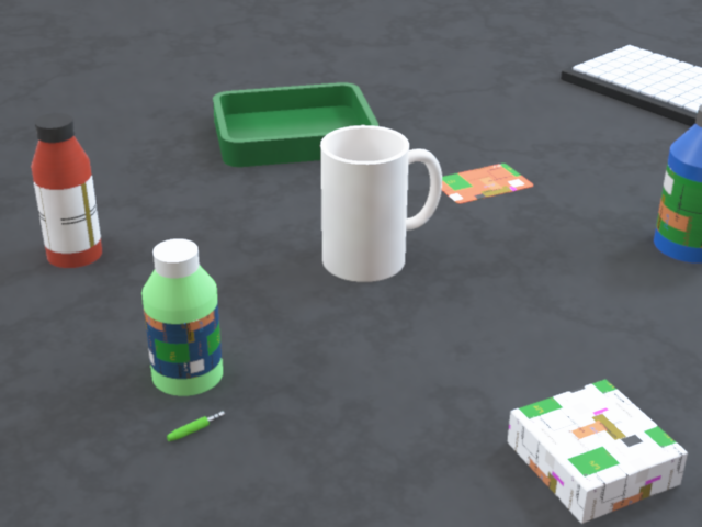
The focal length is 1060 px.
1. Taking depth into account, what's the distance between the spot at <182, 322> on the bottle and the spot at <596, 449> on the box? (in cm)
28.6 cm
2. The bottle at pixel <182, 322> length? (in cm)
11.3 cm
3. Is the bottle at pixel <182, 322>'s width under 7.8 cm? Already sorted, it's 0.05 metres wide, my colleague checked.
yes
